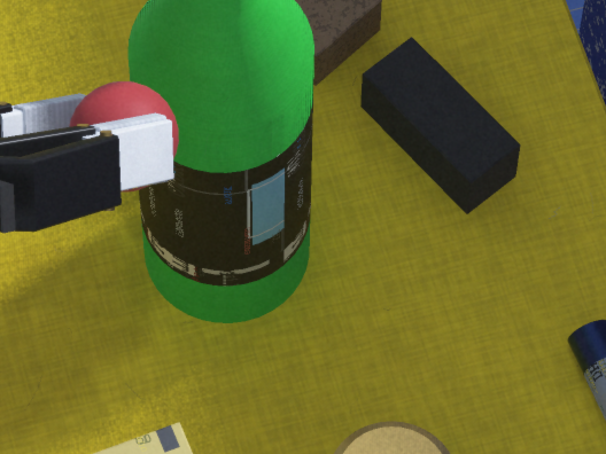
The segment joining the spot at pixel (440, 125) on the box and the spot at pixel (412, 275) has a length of 7 centimeters.
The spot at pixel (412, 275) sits 148.2 centimeters from the camera.
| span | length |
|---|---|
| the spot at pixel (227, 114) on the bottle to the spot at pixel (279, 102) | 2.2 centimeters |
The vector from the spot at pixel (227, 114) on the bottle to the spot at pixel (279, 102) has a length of 2.2 centimeters.
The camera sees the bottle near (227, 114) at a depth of 128.7 centimeters.
